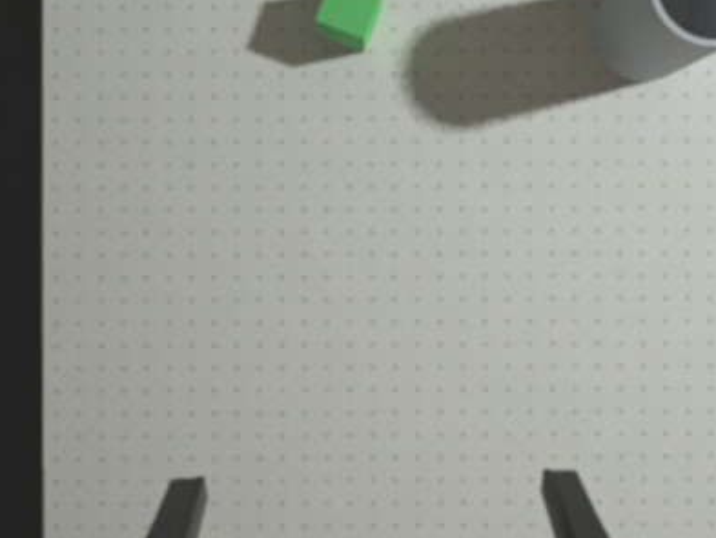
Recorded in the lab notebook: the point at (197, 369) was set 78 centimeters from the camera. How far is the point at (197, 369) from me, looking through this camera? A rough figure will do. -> 78 centimeters
